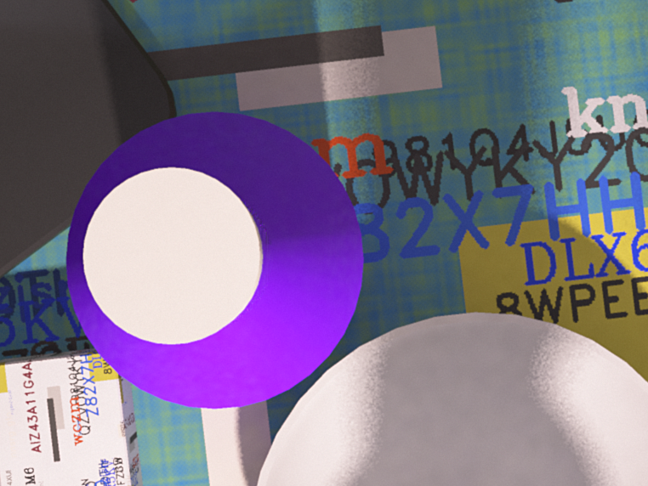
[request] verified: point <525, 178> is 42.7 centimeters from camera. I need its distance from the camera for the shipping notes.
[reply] 42.7 centimeters.
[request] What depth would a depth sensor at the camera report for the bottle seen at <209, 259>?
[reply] 18.3 centimeters.
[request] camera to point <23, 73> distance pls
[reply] 41.7 centimeters.
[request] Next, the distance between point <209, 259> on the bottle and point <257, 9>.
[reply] 25.5 centimeters.
